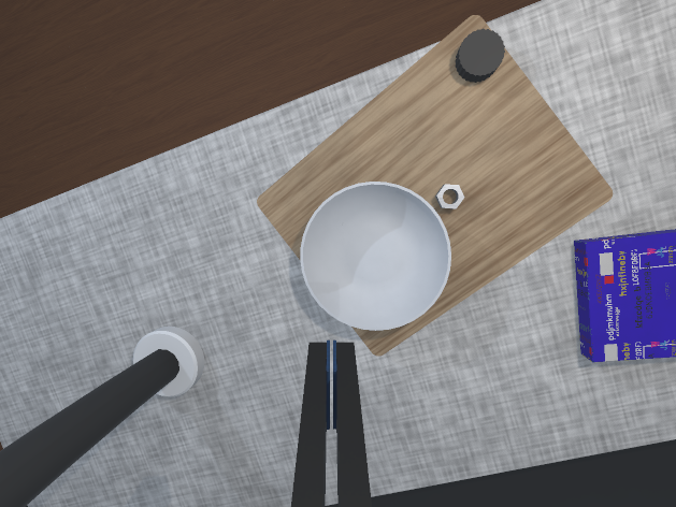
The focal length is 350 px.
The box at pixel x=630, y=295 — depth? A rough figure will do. 0.36 metres
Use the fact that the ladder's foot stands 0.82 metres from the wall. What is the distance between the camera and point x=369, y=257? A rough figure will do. 0.42 metres
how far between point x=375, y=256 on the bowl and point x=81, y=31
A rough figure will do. 1.62 metres
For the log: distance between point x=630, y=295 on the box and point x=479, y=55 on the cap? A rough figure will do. 0.29 metres
